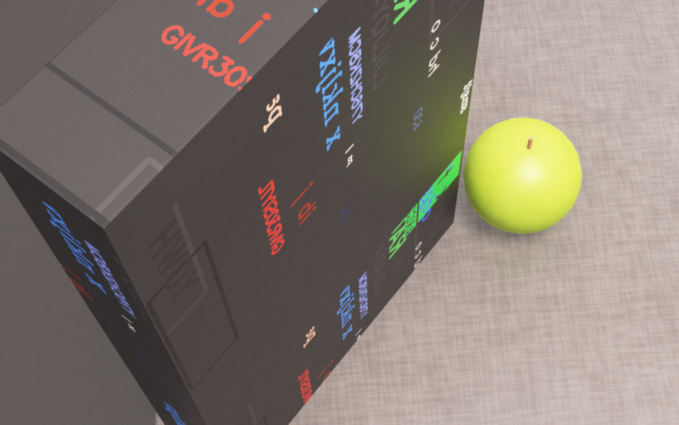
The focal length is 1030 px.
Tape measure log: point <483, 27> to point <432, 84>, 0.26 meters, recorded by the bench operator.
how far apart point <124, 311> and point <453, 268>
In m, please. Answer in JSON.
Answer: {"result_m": 0.283}
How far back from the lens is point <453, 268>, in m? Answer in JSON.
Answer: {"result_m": 0.606}
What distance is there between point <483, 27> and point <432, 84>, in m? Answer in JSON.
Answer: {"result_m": 0.26}
